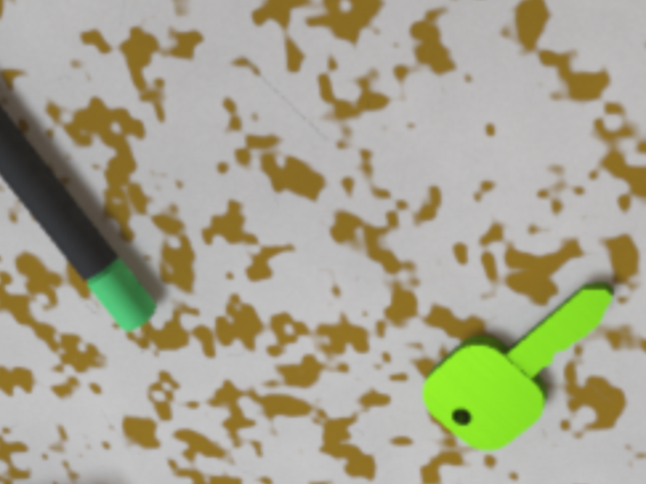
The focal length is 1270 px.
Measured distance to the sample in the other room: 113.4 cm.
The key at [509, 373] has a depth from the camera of 23.1 cm.
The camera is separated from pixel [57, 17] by 23.2 cm.
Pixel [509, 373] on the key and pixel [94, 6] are 9.7 cm apart.
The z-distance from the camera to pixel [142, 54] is 23 cm.
